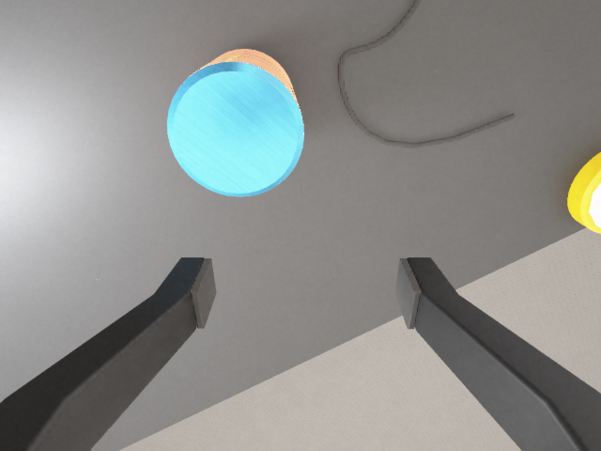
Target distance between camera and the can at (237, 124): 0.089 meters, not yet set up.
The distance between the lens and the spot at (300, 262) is 0.372 meters.
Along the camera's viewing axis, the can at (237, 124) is 0.191 meters out.
